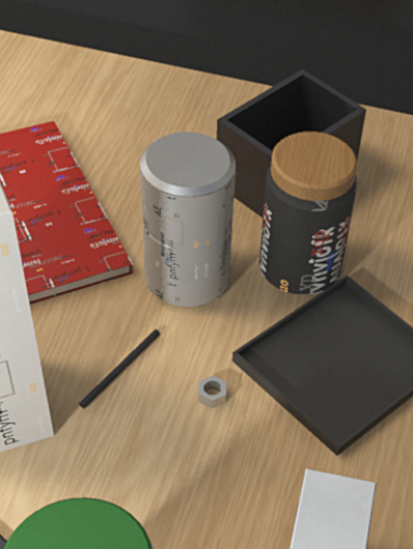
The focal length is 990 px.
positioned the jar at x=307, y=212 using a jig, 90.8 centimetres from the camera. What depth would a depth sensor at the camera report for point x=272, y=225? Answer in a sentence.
Point x=272, y=225 has a depth from the camera of 94.6 centimetres.

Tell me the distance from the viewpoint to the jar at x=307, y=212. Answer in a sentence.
The depth of the jar at x=307, y=212 is 90.8 centimetres.

